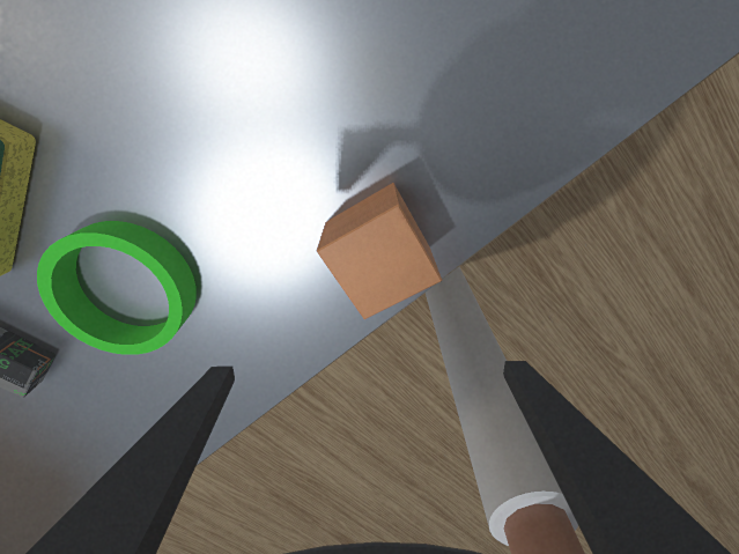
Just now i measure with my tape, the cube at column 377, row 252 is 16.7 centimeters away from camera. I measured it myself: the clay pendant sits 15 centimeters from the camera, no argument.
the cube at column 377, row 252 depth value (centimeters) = 16.7
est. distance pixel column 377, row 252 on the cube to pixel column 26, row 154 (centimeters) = 17.3
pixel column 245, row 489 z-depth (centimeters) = 105.8
